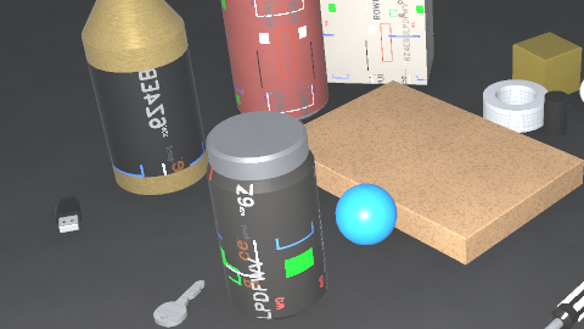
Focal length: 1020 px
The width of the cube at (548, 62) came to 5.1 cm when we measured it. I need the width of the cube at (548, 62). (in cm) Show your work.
True size ≈ 5.1 cm (from the question)
There's nothing to calculate: the width is 5.1 cm.
